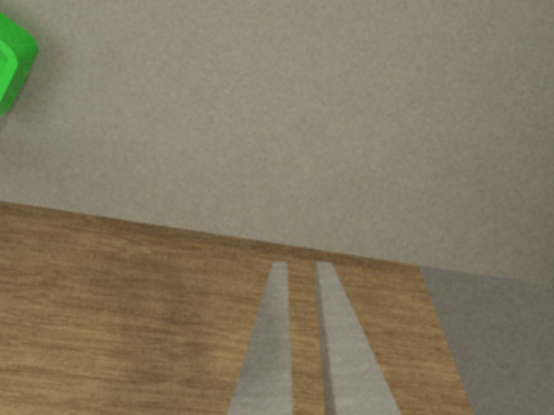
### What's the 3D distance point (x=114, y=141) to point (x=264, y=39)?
approximately 0.2 m

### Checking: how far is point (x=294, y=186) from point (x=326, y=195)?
approximately 0.04 m

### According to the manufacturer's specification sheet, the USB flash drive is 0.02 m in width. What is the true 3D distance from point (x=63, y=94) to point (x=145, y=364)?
approximately 0.49 m

